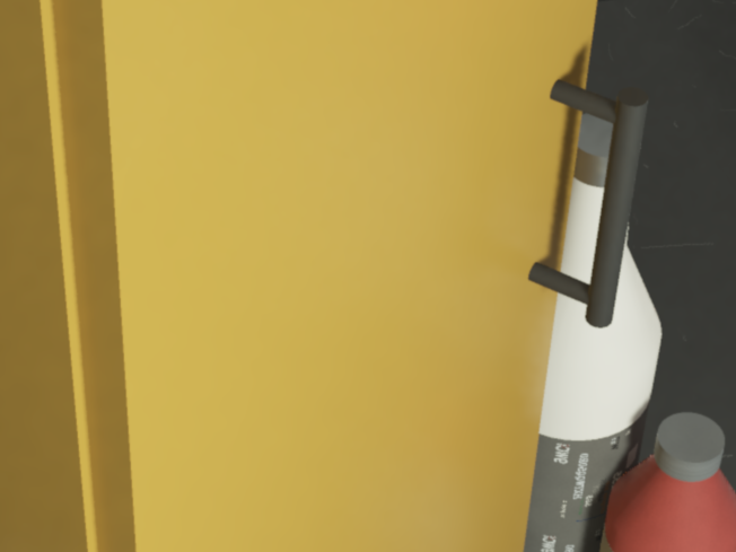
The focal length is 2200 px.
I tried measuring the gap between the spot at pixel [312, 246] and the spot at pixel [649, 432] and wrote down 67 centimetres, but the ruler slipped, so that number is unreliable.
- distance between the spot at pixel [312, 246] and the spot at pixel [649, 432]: 59 centimetres.
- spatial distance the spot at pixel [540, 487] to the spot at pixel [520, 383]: 13 centimetres.
